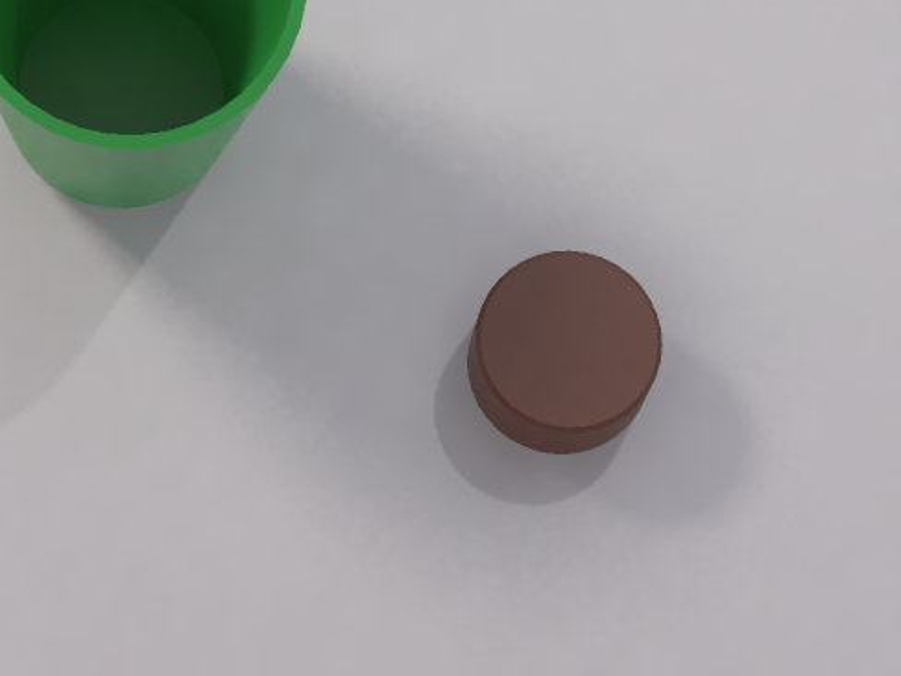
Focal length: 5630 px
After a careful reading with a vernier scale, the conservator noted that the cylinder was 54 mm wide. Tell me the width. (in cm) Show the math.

Actual size ≈ 5.4 cm (given)
So the width is 5.4 cm.
